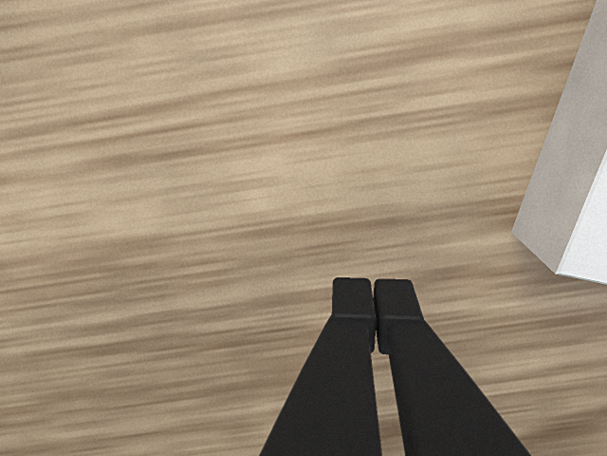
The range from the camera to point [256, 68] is 173 millimeters.
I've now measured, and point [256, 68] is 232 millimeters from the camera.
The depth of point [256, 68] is 232 millimeters.
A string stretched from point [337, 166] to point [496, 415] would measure 158 millimeters.
